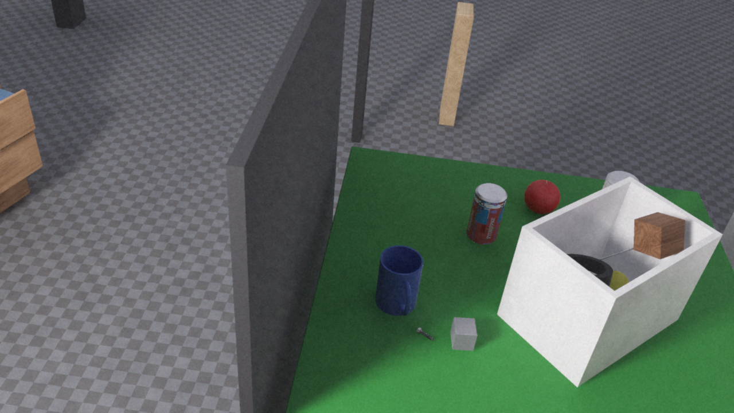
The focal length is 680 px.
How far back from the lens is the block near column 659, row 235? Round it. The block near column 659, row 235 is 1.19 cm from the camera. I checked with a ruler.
About 1.19 meters, going by the photo. Is 1.19 cm a typo?
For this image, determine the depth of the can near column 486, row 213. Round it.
Its depth is about 1.41 meters.
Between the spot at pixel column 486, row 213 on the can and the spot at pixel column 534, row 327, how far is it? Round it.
It comes to 0.28 meters.
